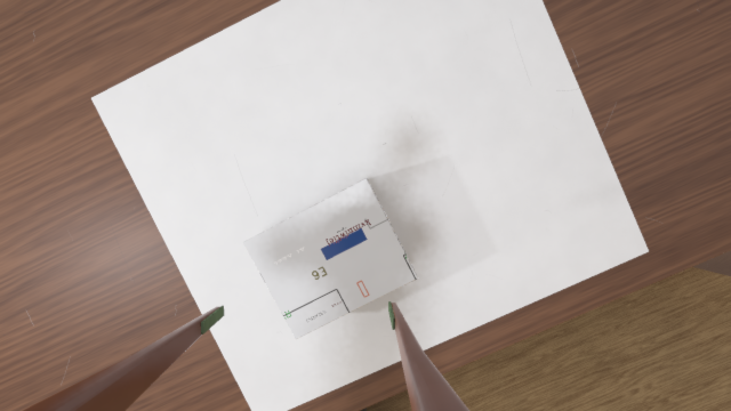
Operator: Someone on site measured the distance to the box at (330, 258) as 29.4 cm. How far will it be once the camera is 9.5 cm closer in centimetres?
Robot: 19.9 cm
